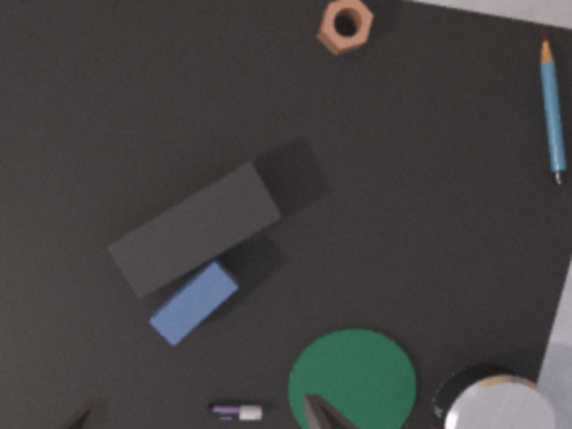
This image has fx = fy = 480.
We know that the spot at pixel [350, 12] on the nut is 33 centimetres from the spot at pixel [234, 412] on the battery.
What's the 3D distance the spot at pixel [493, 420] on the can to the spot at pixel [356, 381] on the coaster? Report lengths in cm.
10.7
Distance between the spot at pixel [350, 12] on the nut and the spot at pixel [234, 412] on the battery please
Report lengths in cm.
33
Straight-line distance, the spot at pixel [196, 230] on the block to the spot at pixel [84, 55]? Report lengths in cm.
16.4
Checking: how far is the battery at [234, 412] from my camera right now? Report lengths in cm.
39.1
